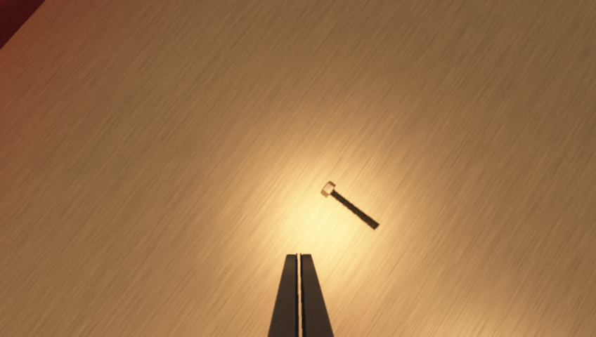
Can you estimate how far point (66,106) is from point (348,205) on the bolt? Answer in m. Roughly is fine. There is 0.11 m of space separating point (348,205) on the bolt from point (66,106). 0.11
